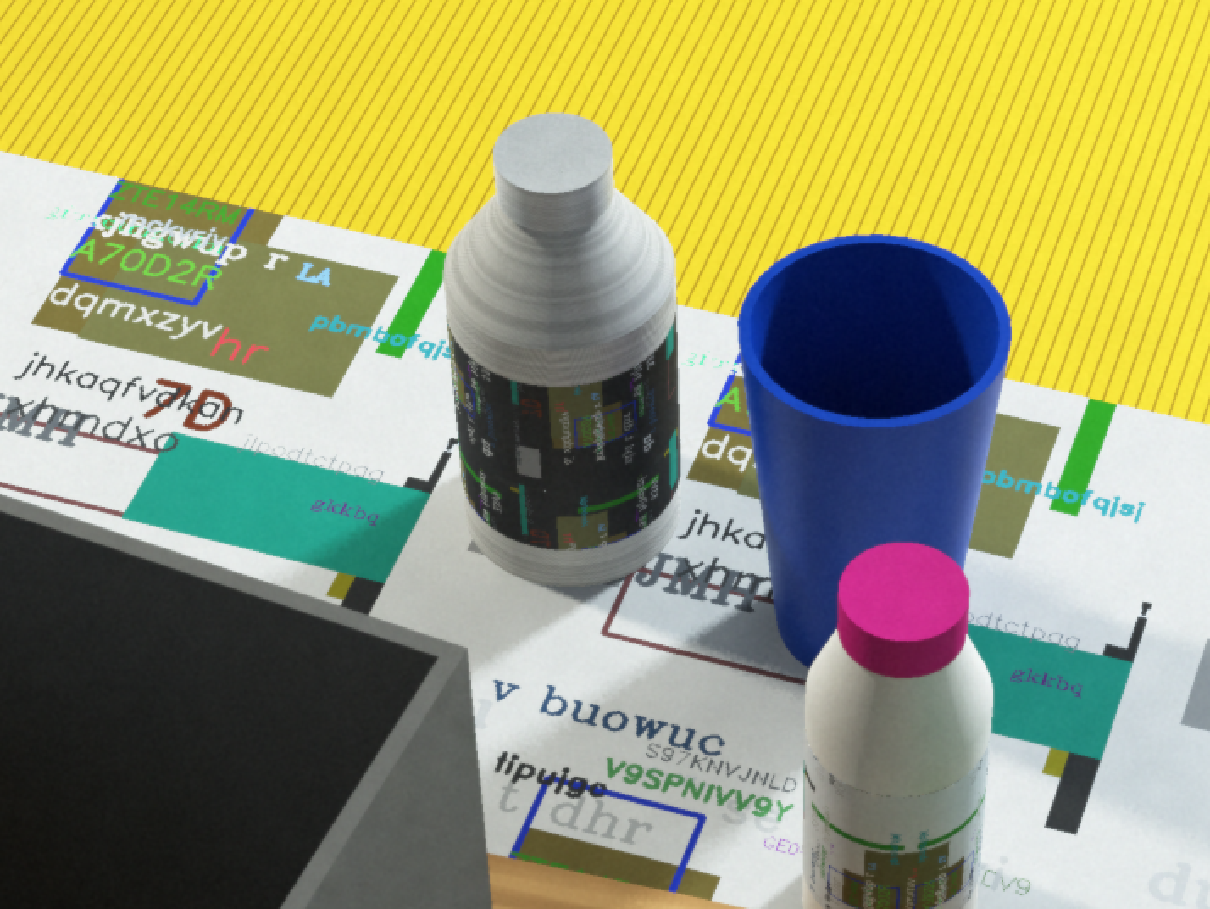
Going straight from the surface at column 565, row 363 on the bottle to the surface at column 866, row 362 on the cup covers 0.08 m.
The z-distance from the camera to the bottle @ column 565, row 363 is 0.9 m.
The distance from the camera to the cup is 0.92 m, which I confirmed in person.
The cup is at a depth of 0.92 m.
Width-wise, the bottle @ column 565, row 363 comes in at 0.06 m.
